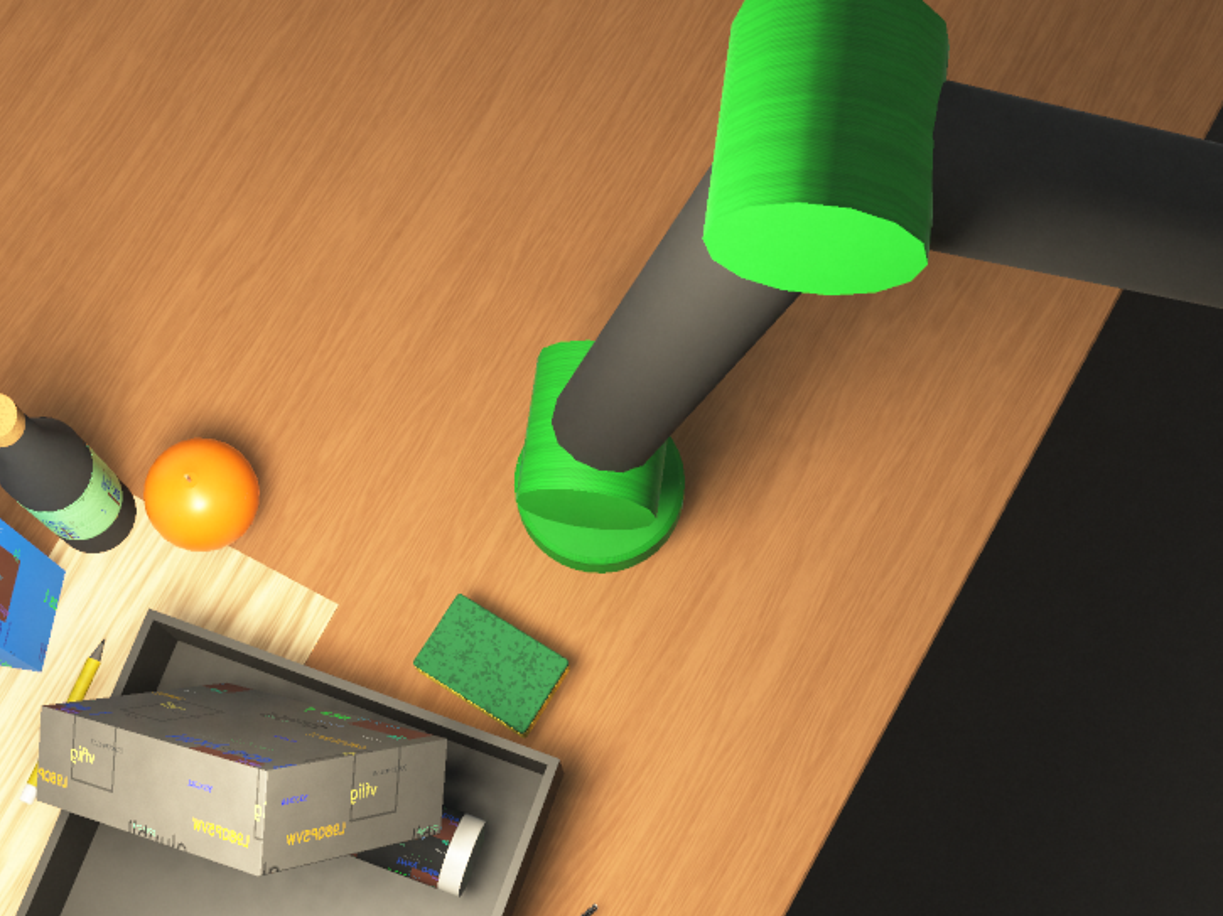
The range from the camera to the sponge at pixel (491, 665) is 1.32 metres.
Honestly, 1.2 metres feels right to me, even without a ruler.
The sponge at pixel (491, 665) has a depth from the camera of 1.32 metres.
